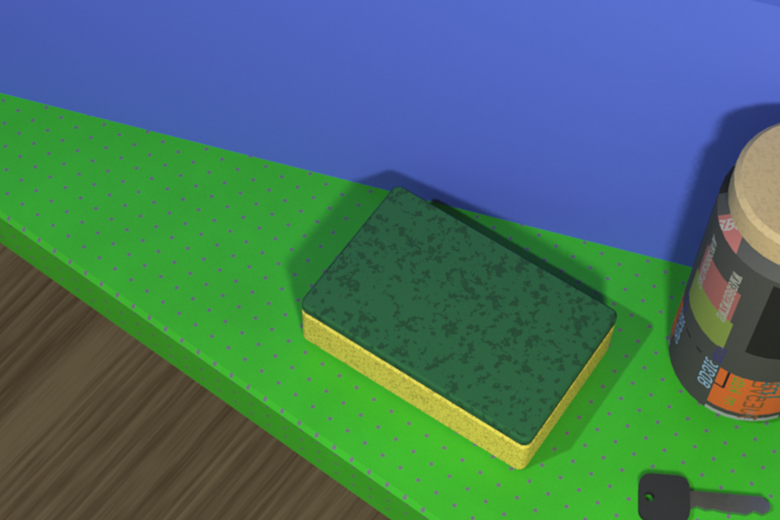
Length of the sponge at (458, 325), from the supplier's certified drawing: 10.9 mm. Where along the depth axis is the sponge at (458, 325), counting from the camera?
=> 67.9 cm
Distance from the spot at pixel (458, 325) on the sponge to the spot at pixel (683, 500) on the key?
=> 11 cm
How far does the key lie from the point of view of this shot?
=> 67.2 cm
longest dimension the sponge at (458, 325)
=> About 10.9 cm, going by the photo. Is 10.9 mm a typo?
